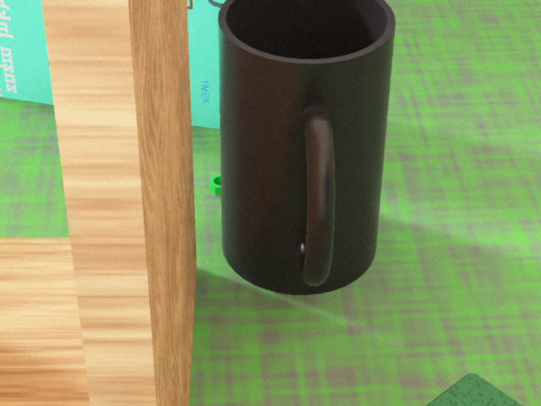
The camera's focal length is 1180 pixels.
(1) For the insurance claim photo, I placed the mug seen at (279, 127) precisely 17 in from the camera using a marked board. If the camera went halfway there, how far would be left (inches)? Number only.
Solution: 8.5
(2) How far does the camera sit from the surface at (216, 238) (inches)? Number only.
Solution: 20
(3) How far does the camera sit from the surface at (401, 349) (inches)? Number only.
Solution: 18
